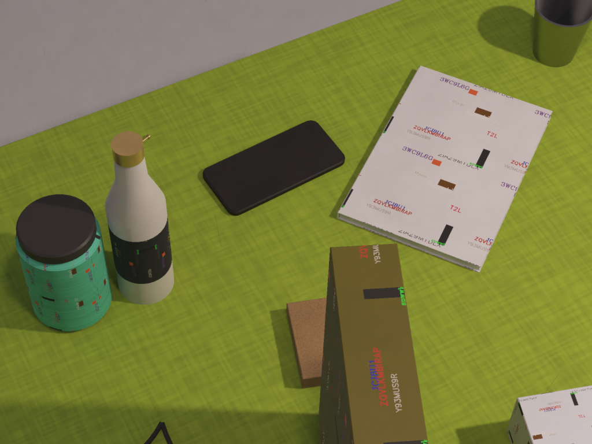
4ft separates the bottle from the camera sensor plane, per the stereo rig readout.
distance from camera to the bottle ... 4ft.
